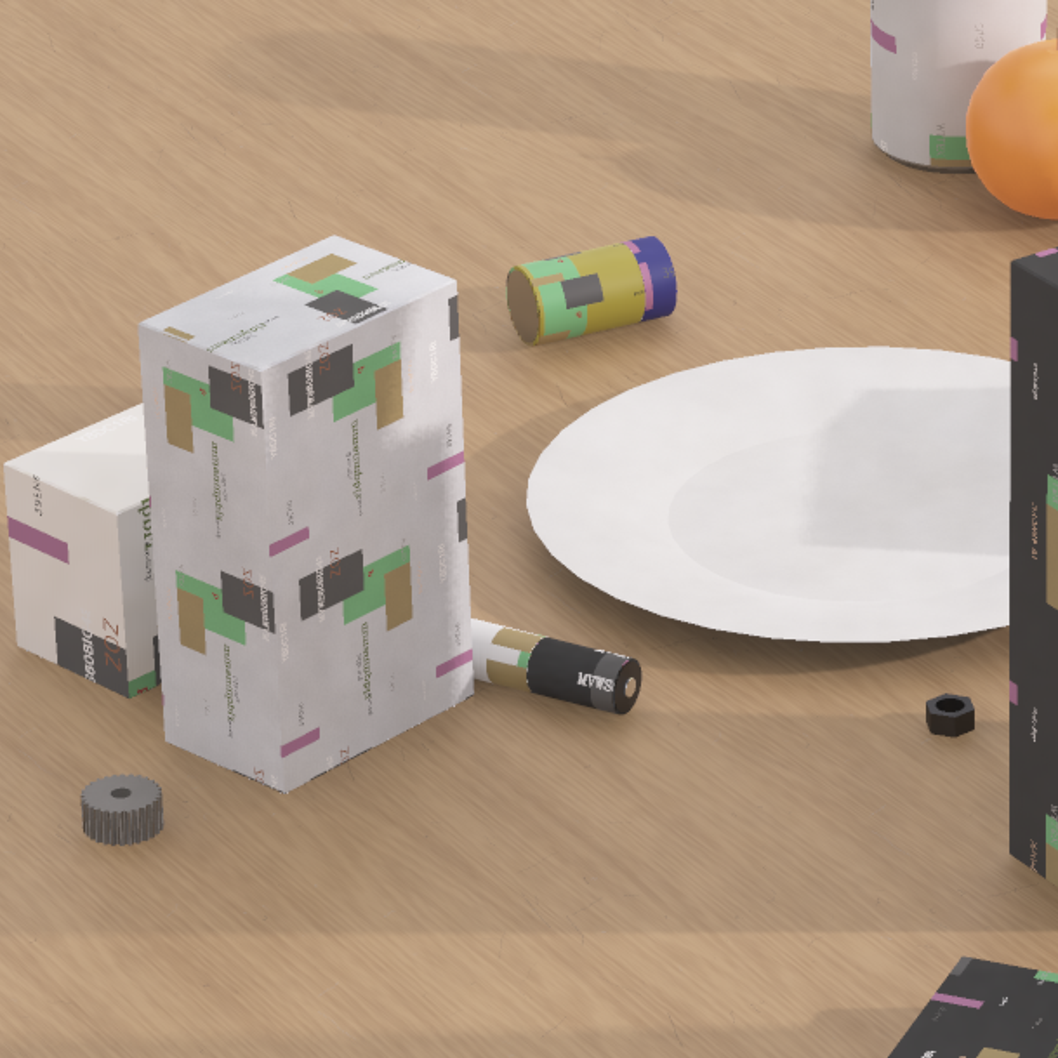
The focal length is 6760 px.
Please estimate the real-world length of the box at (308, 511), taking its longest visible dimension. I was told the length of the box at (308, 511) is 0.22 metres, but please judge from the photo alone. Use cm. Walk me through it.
Depth ≈ 238.9 cm
Endpoints: (293, 253), (327, 770)
Size in pixels = √((327 - 293)² + (770 - 253)²) = 518 px
Real size = depth × size in pixels / focal length = 238.9 × 518 / 6760 = 18.3 cm
